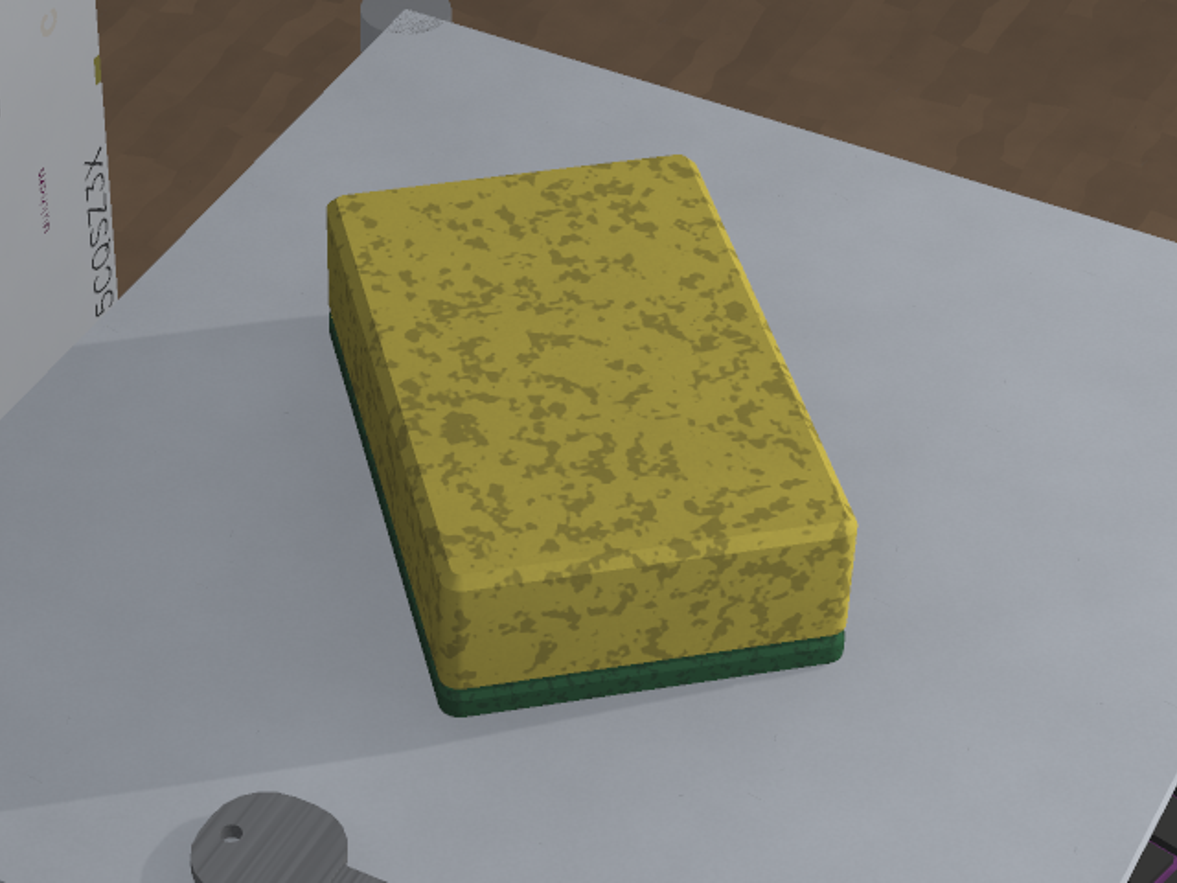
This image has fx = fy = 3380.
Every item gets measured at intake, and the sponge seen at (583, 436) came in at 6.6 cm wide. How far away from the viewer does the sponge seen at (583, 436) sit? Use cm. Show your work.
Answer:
True size = 6.6 cm (your figure)
Opposite edges: (369, 461), (800, 397)
Size in the image = sqrt((800 - 369)^2 + (461 - 397)^2) = 436 px
Distance = focal length * true size / size in the image = 3380 * 6.6 / 436 = 51.2 cm
